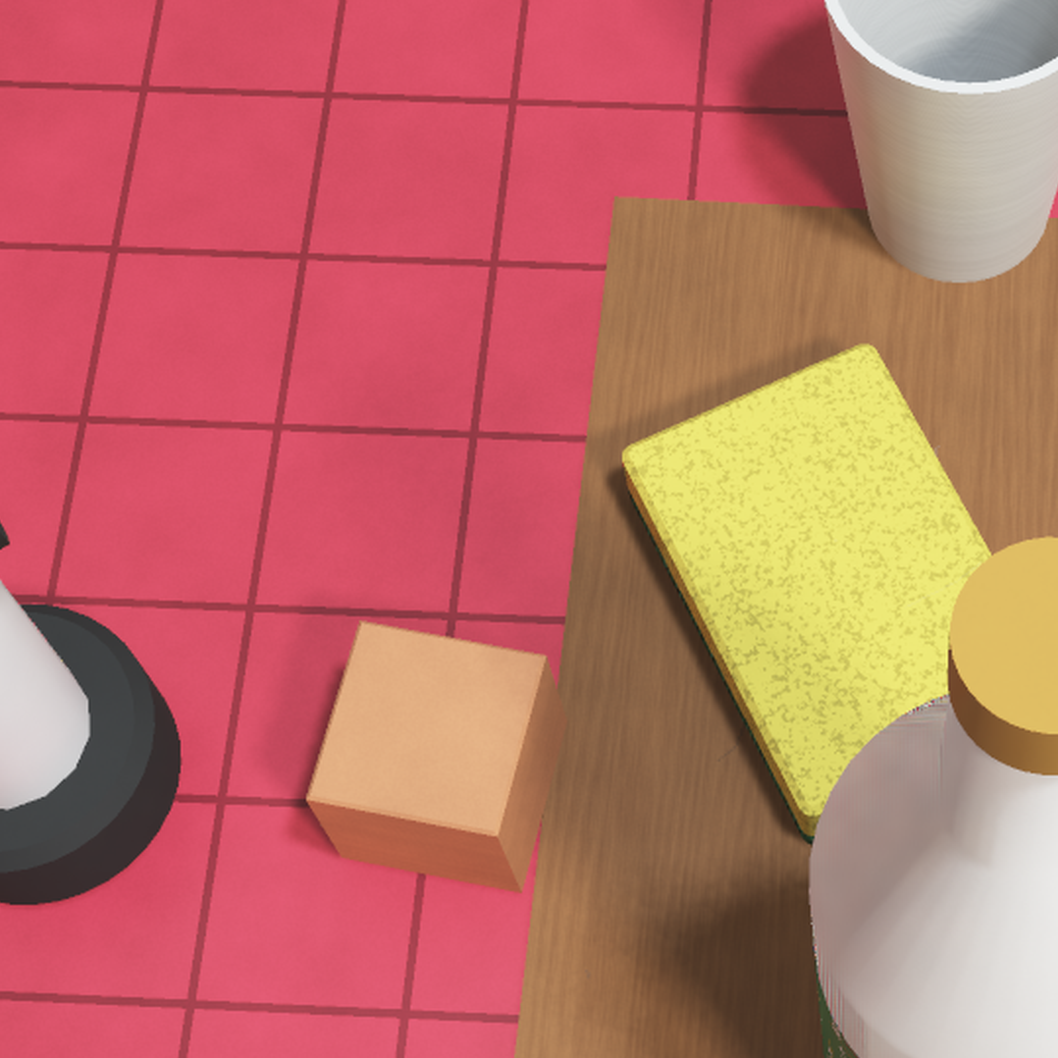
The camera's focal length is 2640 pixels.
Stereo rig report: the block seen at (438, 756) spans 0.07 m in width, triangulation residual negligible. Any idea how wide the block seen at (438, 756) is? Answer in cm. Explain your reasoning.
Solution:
True size = 7.0 cm (your figure)
No estimate is needed, so the answer is 7.0 cm.
